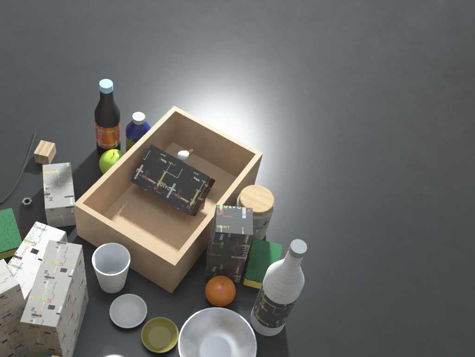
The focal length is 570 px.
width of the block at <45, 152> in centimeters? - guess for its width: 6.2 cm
about 4.6 cm
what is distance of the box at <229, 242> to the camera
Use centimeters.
about 117 cm
